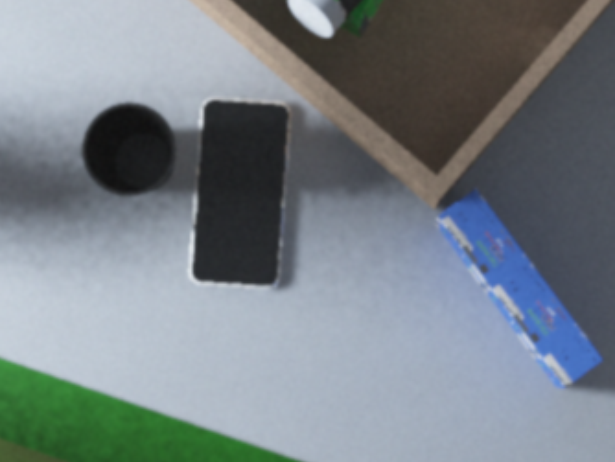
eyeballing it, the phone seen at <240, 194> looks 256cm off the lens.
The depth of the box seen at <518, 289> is 176cm.
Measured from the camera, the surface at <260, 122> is 186cm away.
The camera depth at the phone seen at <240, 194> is 185cm.
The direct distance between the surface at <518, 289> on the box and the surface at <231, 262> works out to 25cm.
